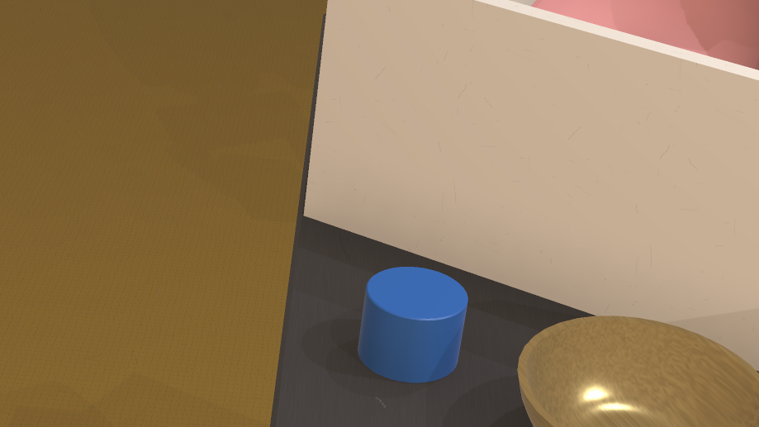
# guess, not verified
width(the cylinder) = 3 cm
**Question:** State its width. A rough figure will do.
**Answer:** about 4 cm

